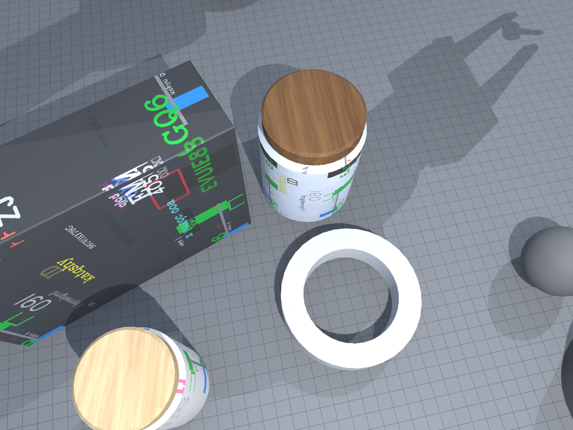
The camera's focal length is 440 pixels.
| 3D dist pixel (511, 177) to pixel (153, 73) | 37 centimeters |
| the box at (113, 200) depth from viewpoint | 25 centimeters |
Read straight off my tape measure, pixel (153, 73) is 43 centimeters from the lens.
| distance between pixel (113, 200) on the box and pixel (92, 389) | 9 centimeters |
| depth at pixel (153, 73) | 43 centimeters |
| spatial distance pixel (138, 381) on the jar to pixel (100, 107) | 15 centimeters |
